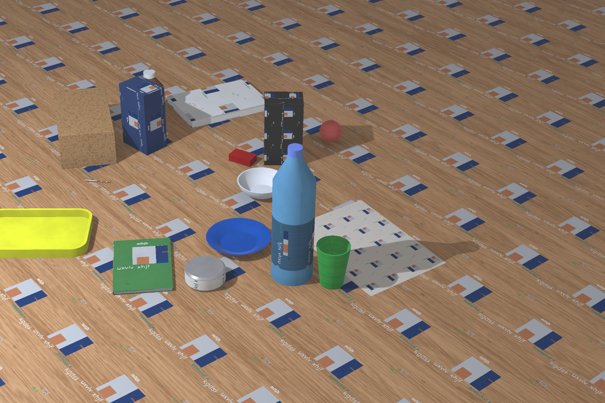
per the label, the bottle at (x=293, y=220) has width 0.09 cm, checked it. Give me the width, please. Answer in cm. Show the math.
0.09 cm can't be right, so I'll go by the picture.
Depth: about 208.4 cm
Edges: (271, 214), (314, 215)
Apparent span = sqrt((314 - 271)^2 + (215 - 214)^2) = 43 px
Focal length: about 1030 px
Real span = depth * apparent span / focal length = 208.4 * 43 / 1030 = 8.7 cm
